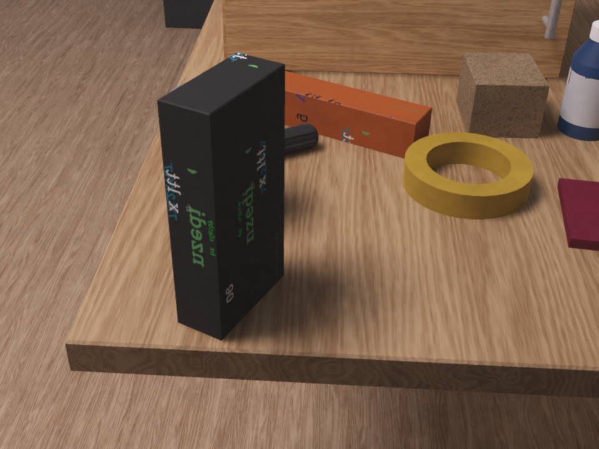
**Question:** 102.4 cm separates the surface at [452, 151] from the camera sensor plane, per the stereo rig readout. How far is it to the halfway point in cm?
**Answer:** 51.2

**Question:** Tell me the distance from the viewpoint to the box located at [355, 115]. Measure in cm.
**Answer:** 104.9

